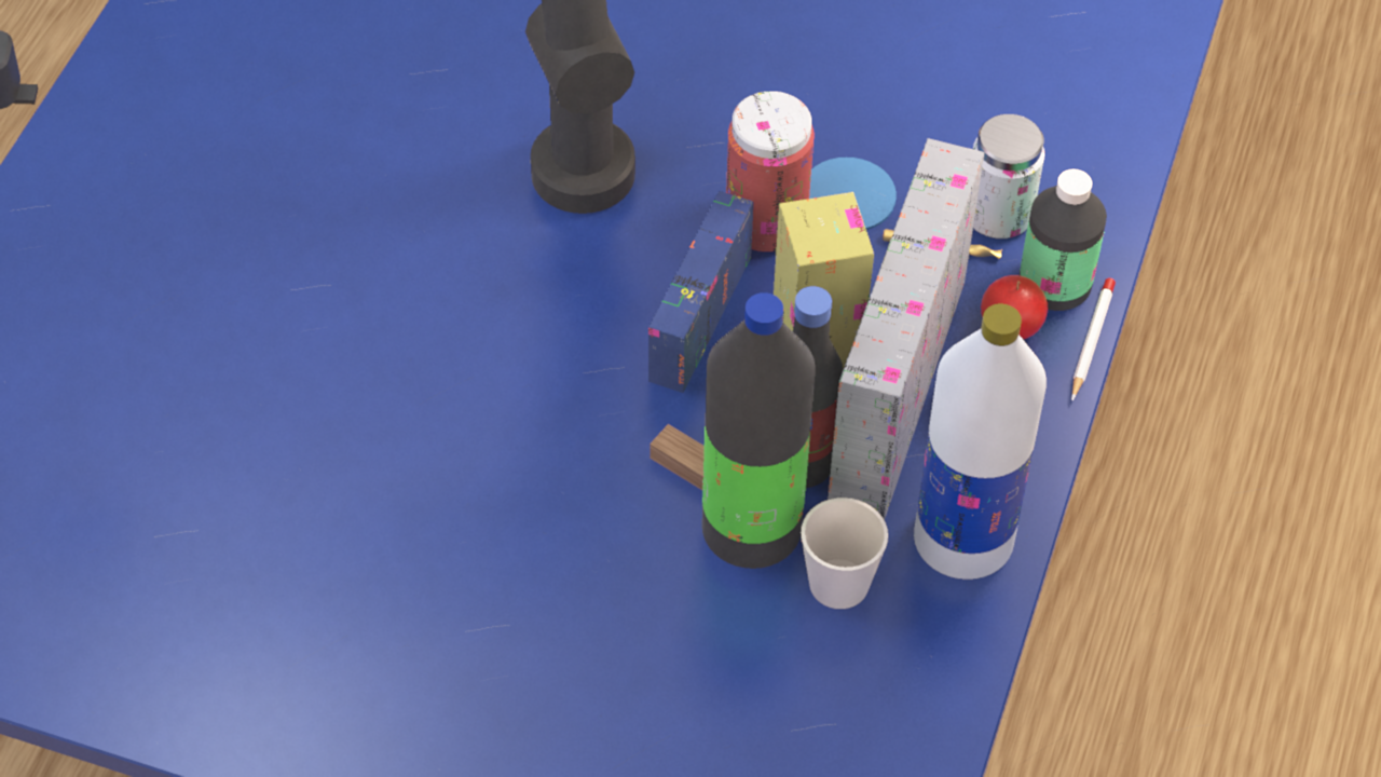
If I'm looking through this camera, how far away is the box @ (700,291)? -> 2.39 m
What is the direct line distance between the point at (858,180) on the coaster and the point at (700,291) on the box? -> 0.27 m
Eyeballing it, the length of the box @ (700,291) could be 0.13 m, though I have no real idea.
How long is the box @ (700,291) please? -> 0.19 m
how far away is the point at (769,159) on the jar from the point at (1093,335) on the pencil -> 0.34 m
